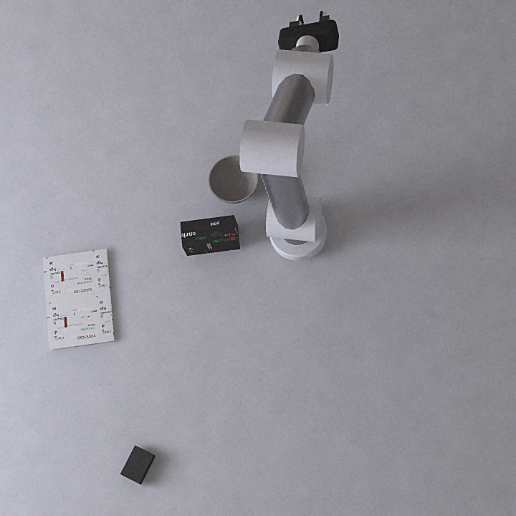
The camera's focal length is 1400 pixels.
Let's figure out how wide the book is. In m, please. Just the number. 0.16
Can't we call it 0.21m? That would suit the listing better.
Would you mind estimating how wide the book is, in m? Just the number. 0.16
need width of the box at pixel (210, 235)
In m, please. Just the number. 0.08
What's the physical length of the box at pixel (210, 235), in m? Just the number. 0.13
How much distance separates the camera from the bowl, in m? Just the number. 3.34
